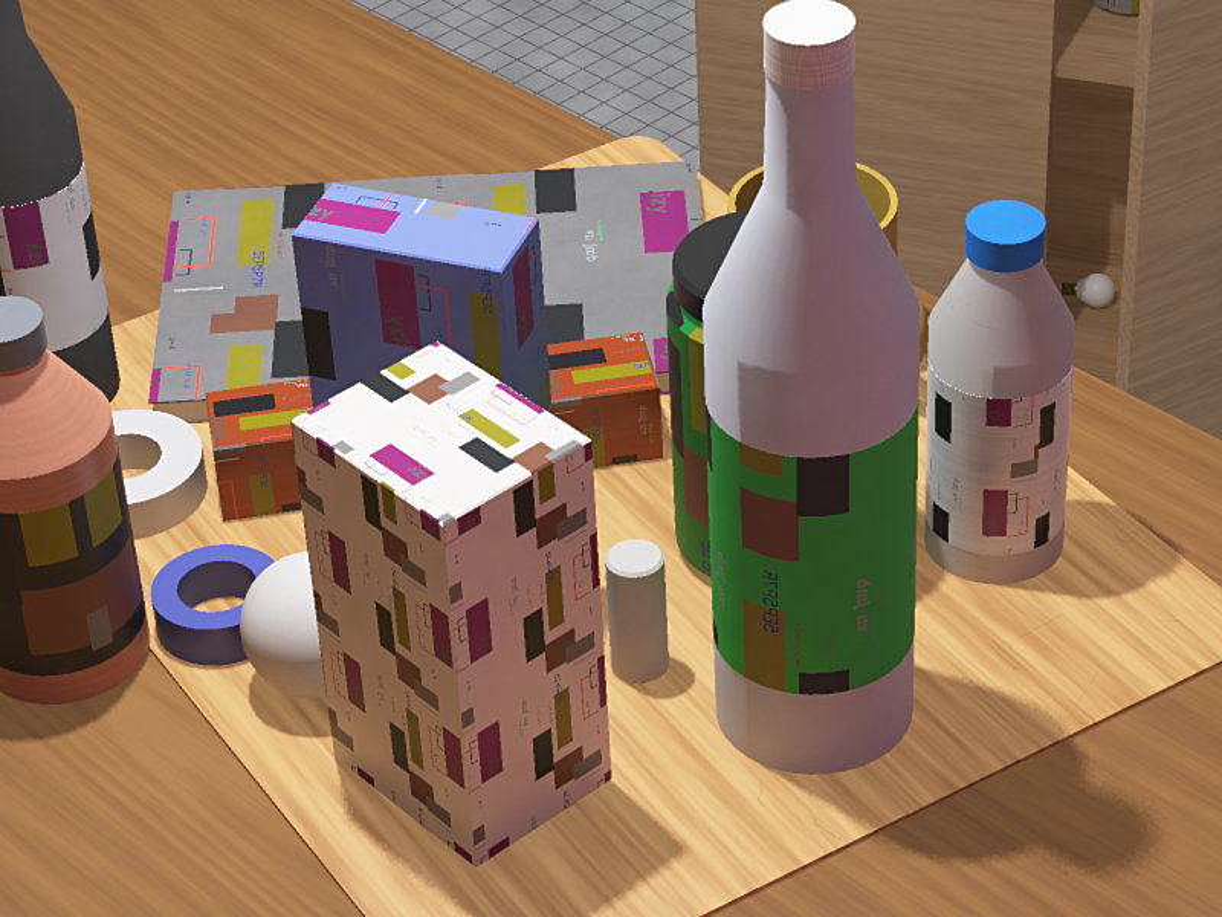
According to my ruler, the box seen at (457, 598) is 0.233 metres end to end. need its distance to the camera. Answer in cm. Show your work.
True span = 23.3 cm, as given
Opposite edges: (429, 346), (496, 852)
Span in the image = sqrt((496 - 429)^2 + (852 - 346)^2) = 510 px
Focal length ≈ 3210 px
Distance = focal length * true span / span in the image = 3210 * 23.3 / 510 = 146.7 cm
